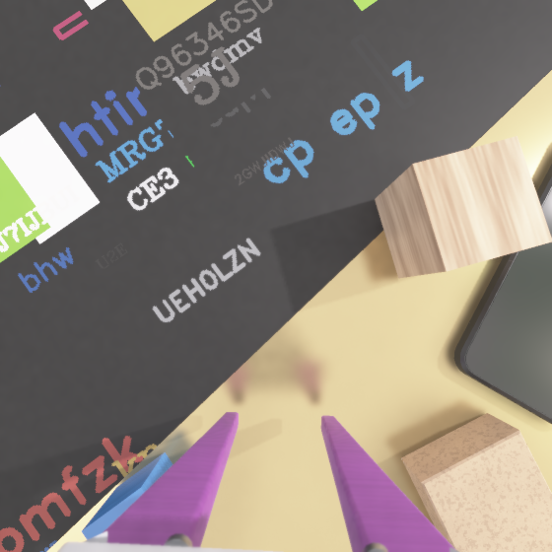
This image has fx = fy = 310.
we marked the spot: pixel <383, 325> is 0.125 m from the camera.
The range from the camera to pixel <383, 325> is 0.125 m.
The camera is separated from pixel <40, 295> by 0.123 m.
